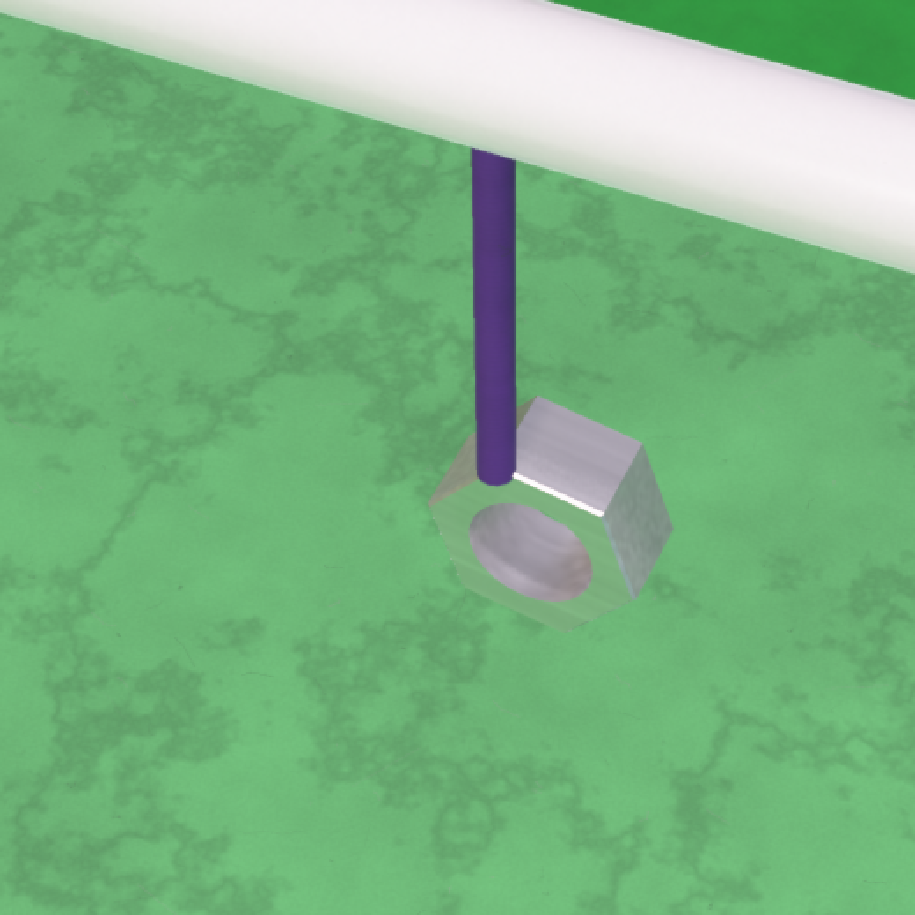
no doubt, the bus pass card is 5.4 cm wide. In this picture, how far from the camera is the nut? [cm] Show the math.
Real size ≈ 2.1 cm
Edges: (451, 468), (654, 561)
Size in pixels = √((654 − 451)² + (561 − 468)²) = 223 px
Focal length ≈ 2890 px
Depth = focal length × real size ÷ size in pixels = 2890 × 2.1 ÷ 223 = 27.2 cm
